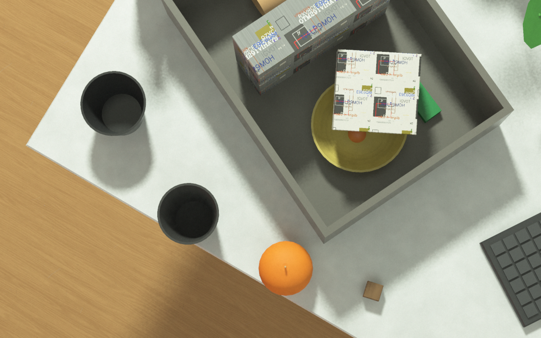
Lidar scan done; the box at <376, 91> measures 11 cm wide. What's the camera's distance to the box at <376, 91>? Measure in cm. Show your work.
Actual size = 11.0 cm (from the question)
Edges: (334, 89), (418, 94)
Apparent size = sqrt((418 - 334)^2 + (94 - 89)^2) = 84 px
Focal length ≈ 1210 px
Depth = focal length * actual size / apparent size = 1210 * 11.0 / 84 = 158.5 cm
